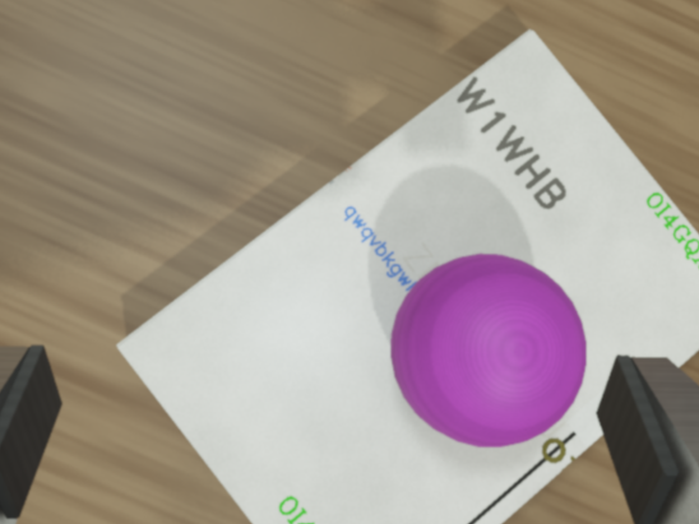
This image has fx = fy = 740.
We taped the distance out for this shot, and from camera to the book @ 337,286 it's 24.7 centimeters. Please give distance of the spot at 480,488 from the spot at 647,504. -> 13.5 centimeters
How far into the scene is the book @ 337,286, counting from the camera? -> 24.7 centimeters
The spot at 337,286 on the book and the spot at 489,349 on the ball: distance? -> 6.8 centimeters
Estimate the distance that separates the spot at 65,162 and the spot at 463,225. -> 14.2 centimeters
